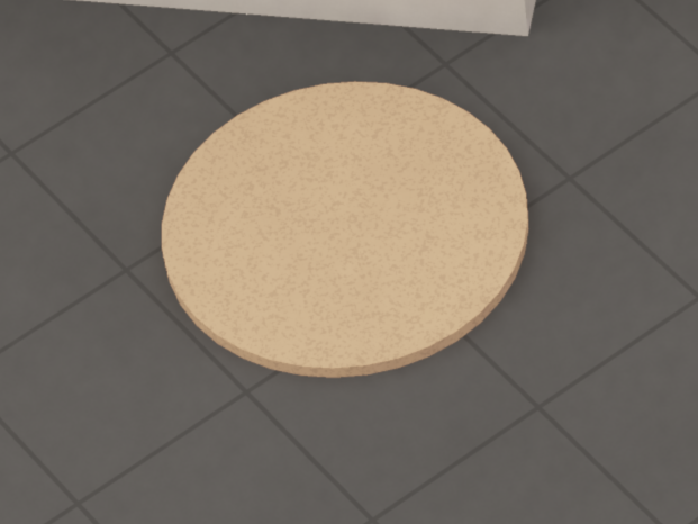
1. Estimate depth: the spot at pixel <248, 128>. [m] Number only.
1.29
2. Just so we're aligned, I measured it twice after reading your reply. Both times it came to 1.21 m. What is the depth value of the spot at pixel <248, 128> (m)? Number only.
1.21
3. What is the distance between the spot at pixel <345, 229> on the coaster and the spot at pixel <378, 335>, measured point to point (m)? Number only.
0.03
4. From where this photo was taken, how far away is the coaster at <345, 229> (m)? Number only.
1.19
